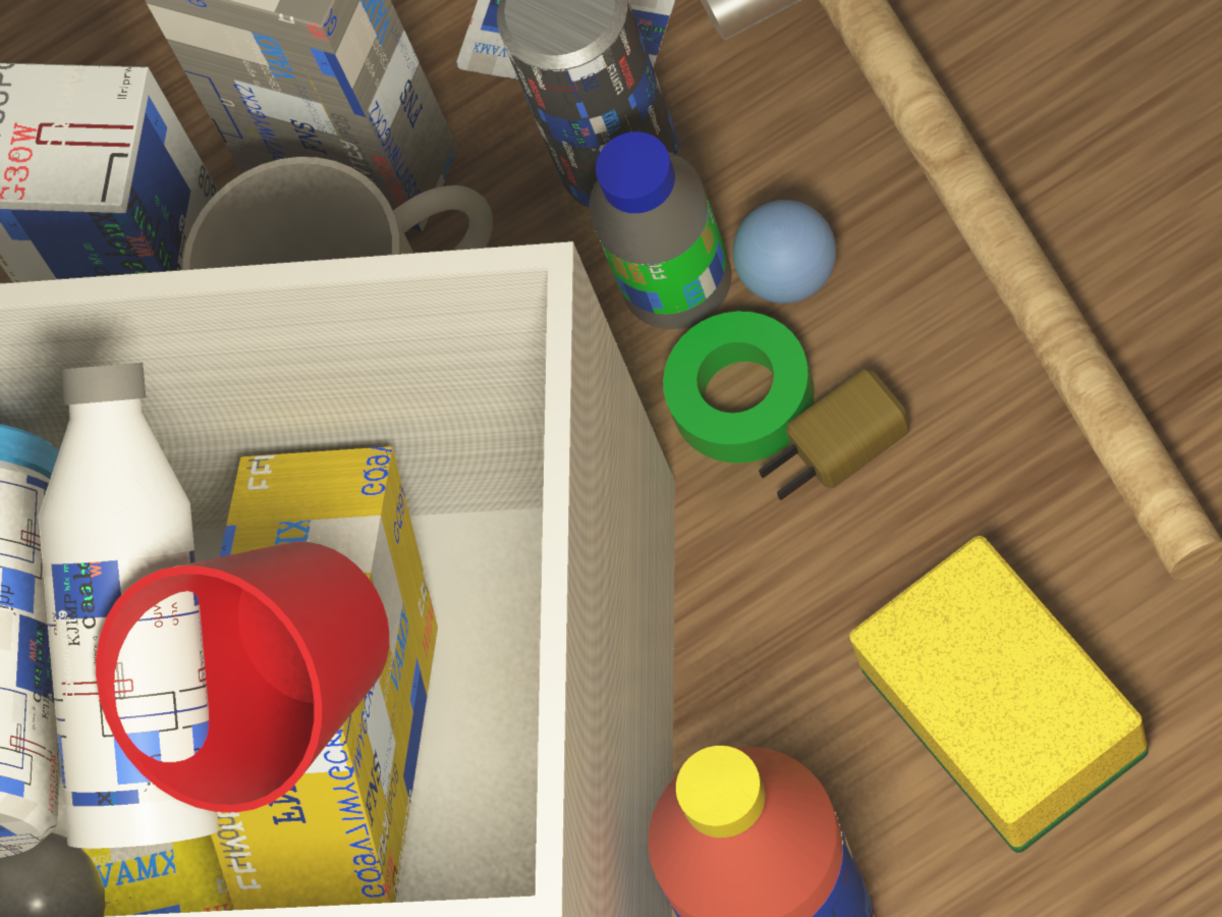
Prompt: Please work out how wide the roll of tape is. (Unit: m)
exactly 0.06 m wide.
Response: 0.06 m

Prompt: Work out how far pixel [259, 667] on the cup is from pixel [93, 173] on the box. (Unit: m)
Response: 0.25 m

